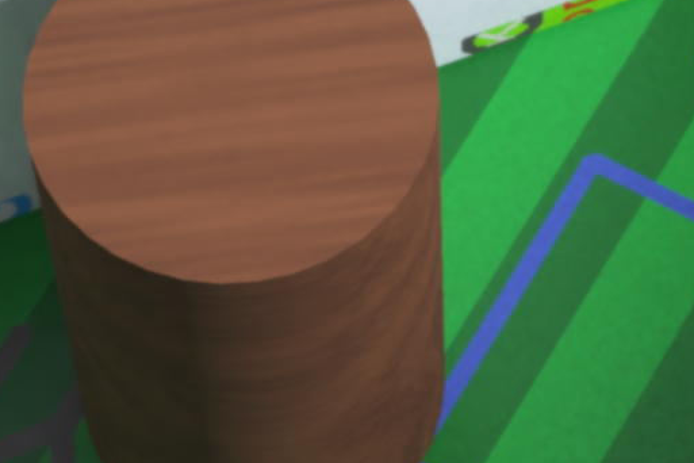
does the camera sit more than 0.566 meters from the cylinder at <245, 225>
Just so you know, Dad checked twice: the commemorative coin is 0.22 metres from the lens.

nope

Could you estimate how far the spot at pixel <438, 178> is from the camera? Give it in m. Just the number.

0.423

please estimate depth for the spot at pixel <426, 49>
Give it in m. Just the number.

0.414

